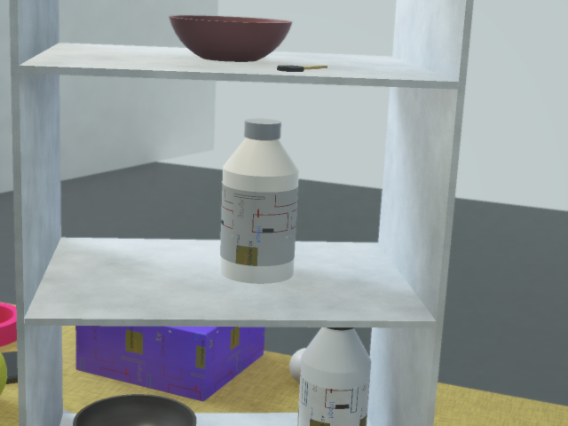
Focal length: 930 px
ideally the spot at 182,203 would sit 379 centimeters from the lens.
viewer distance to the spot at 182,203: 474 centimeters.
